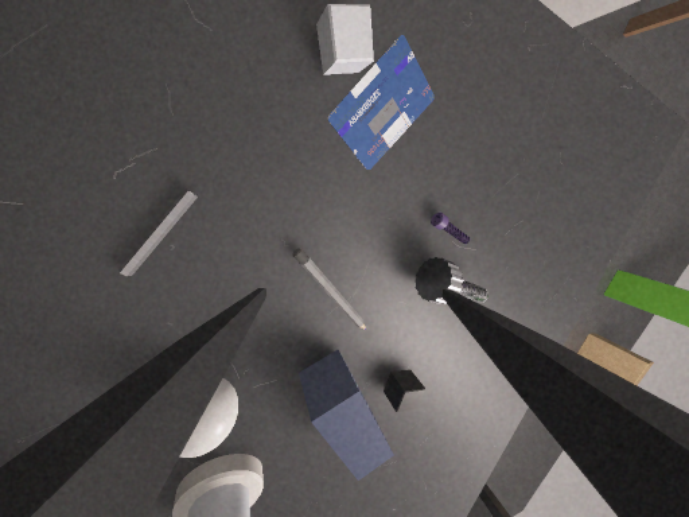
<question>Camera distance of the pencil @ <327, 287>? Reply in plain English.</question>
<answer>The pencil @ <327, 287> sits about 22.9 cm away.</answer>
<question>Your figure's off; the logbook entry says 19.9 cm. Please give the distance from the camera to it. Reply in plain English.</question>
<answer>That's 19.9 cm.</answer>
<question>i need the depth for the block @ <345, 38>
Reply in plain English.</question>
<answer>12.9 cm.</answer>
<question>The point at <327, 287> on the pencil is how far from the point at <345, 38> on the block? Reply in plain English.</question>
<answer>I get 15.8 cm.</answer>
